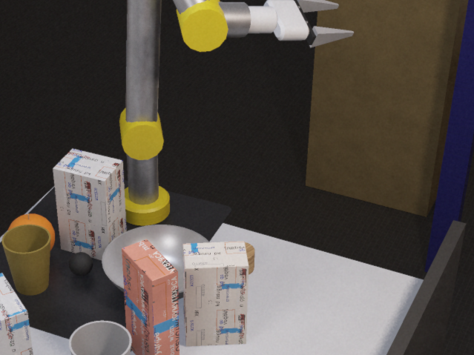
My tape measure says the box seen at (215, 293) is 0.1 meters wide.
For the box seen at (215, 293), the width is 0.1 meters.
